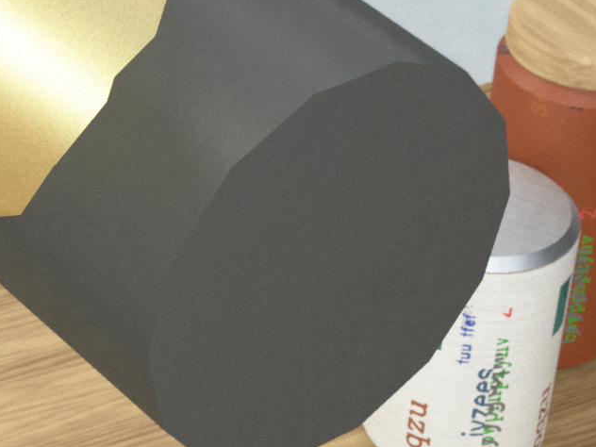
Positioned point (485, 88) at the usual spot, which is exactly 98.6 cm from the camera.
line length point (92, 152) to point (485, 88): 65 cm
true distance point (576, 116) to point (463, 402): 9.4 cm
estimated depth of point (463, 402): 77.8 cm
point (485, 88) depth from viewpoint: 98.6 cm
